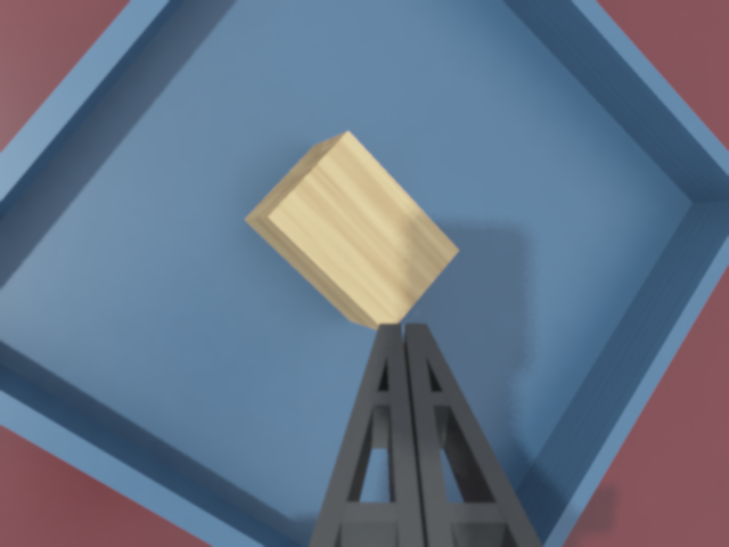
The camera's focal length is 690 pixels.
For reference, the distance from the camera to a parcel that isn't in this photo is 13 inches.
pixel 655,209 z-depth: 9 inches
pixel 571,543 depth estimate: 9 inches
